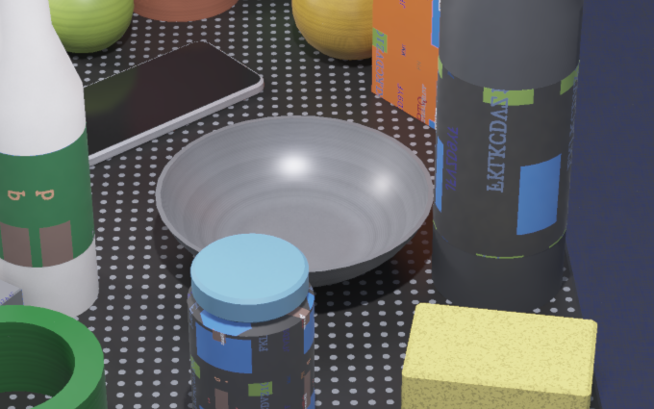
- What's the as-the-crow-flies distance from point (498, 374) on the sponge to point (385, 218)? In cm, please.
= 18.9
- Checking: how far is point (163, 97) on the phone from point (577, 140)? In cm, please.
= 128.1
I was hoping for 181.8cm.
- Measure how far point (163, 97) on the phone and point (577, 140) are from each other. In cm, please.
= 128.1
